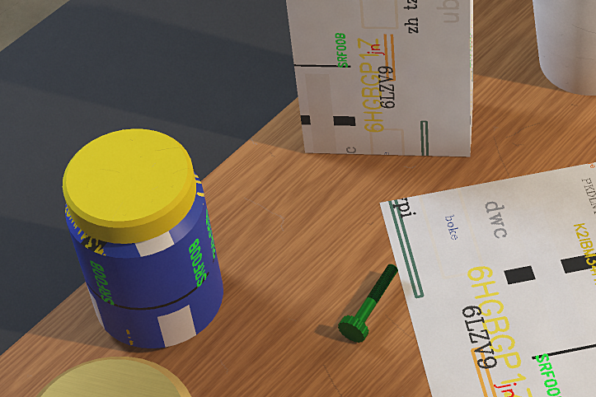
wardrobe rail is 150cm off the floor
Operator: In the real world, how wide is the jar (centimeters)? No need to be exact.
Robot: 6cm
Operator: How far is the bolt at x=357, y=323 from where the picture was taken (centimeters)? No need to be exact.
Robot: 73cm
